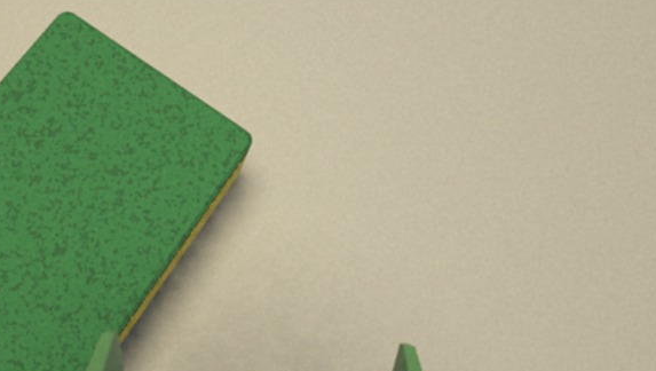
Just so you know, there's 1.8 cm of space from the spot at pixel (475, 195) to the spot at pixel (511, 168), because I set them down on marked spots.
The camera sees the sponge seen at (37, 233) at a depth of 14.6 cm.
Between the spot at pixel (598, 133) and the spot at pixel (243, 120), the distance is 13.6 cm.
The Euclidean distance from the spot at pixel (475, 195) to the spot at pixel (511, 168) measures 1.8 cm.
